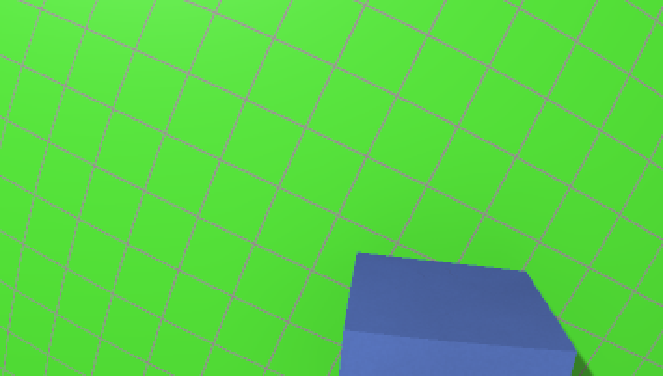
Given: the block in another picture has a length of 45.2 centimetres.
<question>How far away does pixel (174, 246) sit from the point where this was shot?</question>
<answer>15.5 centimetres</answer>
